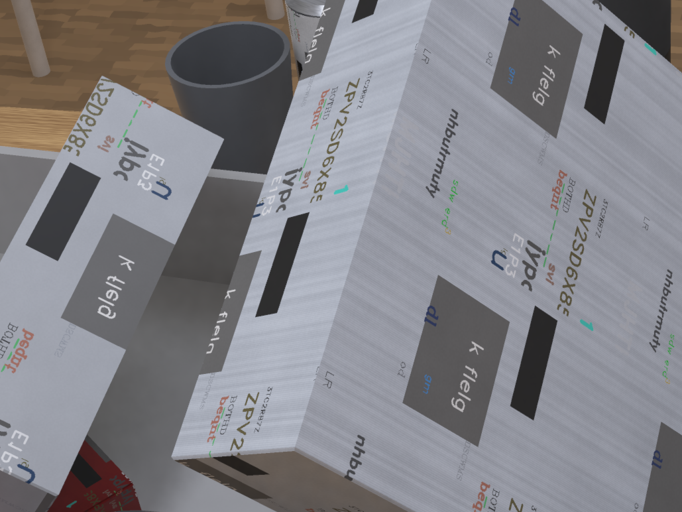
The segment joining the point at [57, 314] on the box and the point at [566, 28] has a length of 242 mm.
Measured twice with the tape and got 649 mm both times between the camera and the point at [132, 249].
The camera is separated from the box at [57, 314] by 621 mm.
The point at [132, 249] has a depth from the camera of 649 mm.
